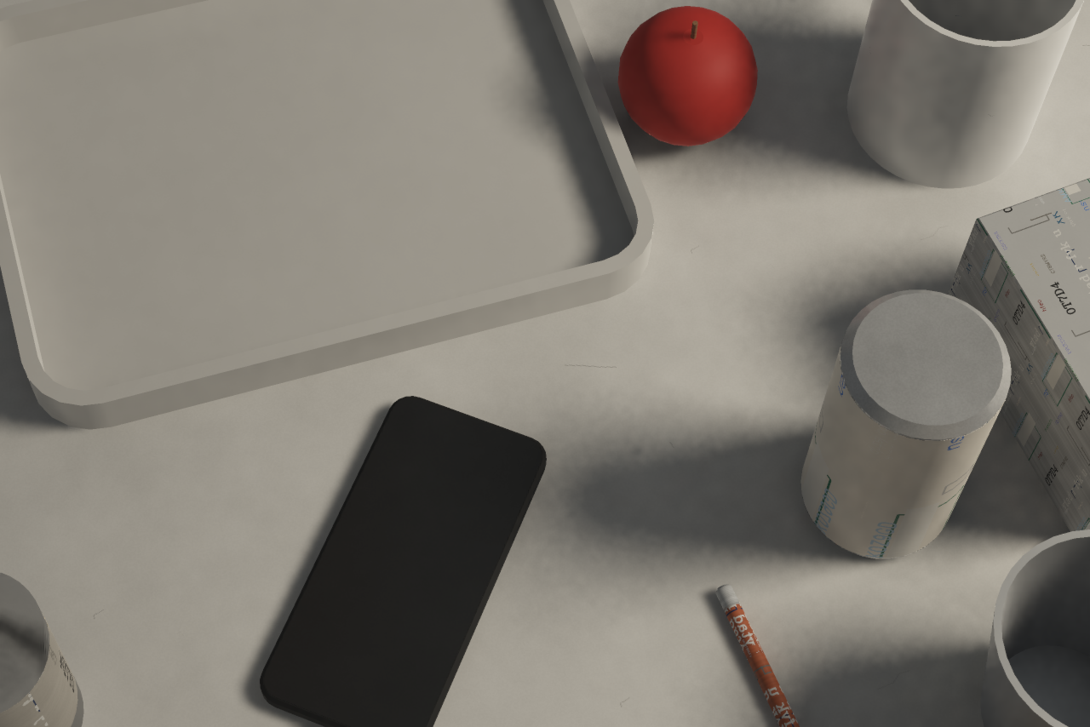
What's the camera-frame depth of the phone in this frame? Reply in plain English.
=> About 87.2 centimeters from the camera.
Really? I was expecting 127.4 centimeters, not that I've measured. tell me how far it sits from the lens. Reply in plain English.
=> I'd estimate 87.2 centimeters.
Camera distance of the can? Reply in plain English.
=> Looks like 78.4 centimeters.
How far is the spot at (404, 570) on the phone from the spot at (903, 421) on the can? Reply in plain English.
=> They're about 22.3 centimeters apart.
